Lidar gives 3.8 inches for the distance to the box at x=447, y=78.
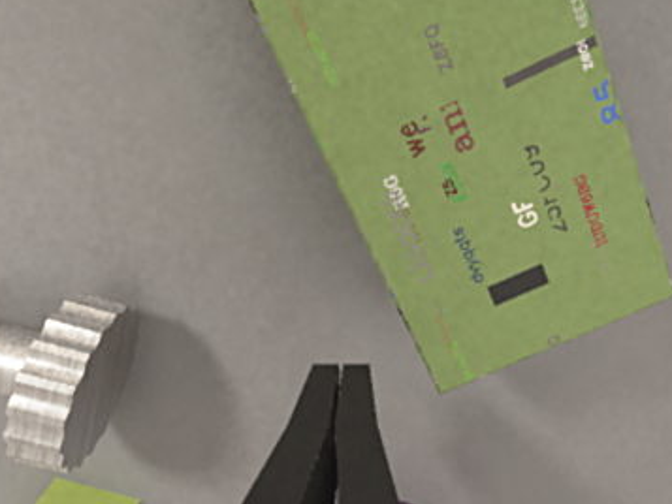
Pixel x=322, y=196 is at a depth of 6.2 inches.
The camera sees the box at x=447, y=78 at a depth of 3.8 inches.
